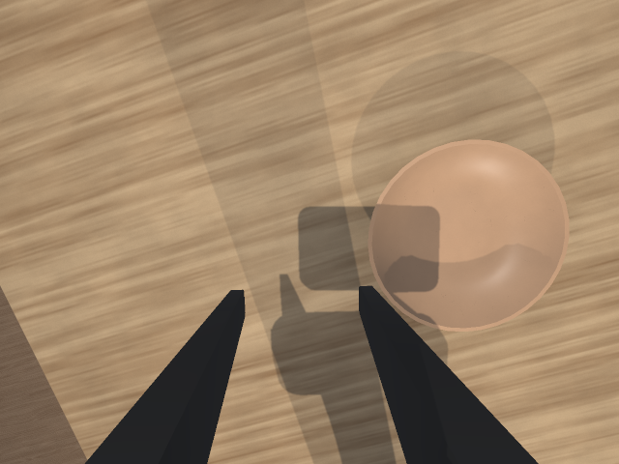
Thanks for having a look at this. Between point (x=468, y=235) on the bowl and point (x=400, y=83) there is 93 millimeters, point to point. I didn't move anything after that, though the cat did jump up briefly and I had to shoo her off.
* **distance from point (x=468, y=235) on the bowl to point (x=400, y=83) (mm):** 93
